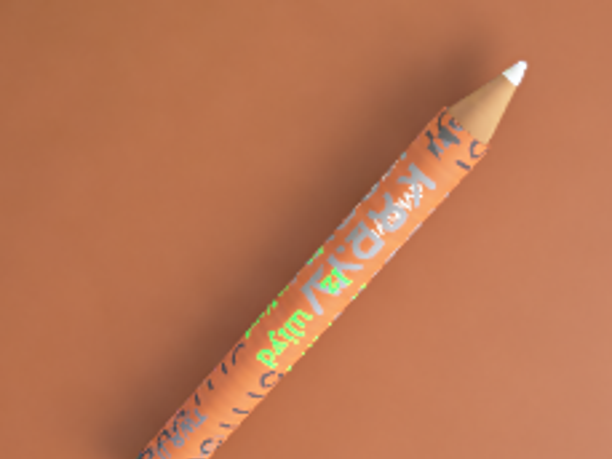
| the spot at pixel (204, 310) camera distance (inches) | 9 |
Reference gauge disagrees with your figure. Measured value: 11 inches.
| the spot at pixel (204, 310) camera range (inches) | 11 |
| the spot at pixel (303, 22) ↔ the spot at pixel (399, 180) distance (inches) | 2 |
